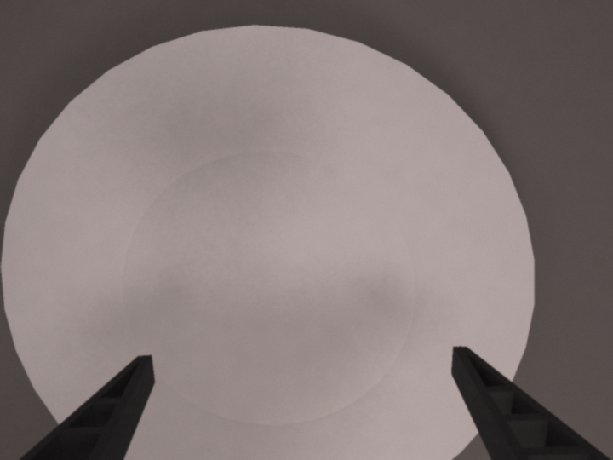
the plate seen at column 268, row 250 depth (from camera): 27cm
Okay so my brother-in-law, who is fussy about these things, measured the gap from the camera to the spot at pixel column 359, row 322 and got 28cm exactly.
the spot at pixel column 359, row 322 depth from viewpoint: 28cm
